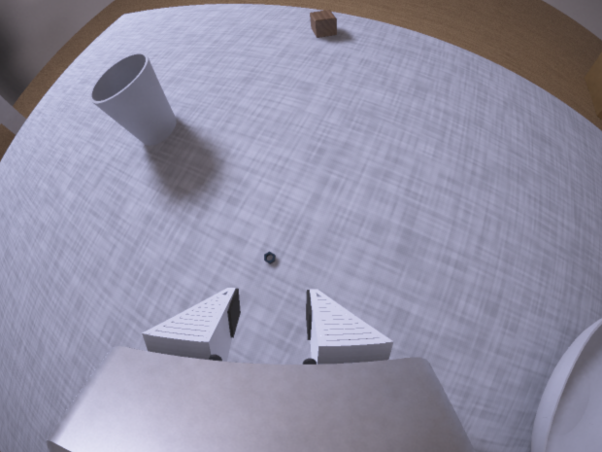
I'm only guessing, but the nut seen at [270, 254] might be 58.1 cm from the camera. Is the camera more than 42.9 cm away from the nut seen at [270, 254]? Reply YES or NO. NO
